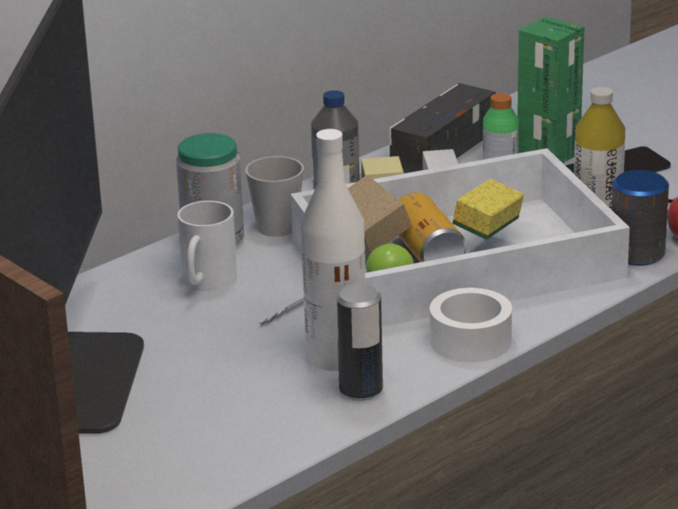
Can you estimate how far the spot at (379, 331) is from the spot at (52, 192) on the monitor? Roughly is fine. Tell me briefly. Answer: Close to 0.4 meters.
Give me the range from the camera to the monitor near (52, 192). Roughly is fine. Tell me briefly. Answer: I'd say 2.3 meters.
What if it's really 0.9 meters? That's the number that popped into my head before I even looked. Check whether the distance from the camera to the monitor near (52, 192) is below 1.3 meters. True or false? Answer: false
